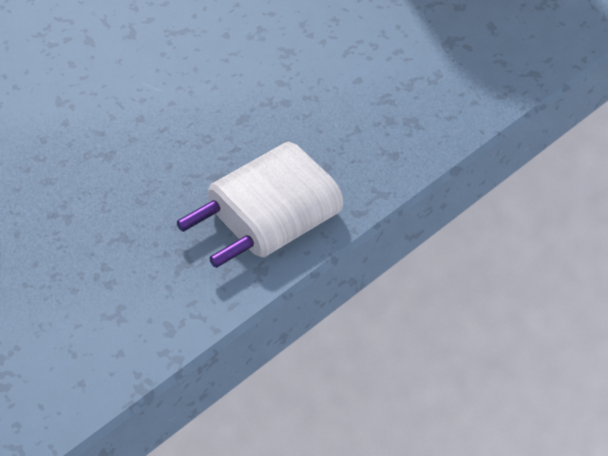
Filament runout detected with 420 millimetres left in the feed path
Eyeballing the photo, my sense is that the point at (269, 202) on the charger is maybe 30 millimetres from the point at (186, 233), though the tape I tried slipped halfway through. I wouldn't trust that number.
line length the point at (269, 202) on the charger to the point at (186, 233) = 32 millimetres
